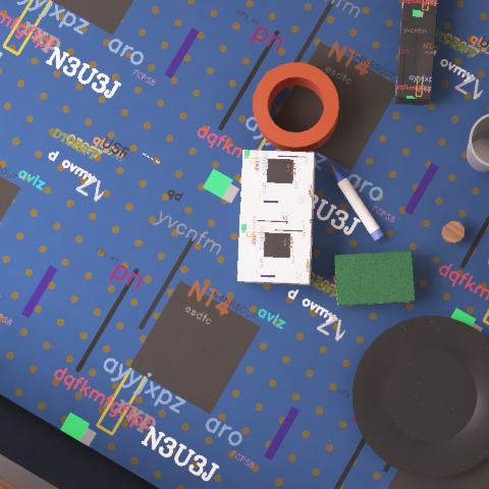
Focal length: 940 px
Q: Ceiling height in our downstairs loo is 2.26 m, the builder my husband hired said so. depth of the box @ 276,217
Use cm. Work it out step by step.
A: True size ~ 17.4 cm
Edges: (273, 284), (278, 151)
Apparent size = sqrt((278 - 273)**2 + (284 - 151)**2) = 133 px
Distance = focal length * true size / apparent size = 940 * 17.4 / 133 = 123.0 cm
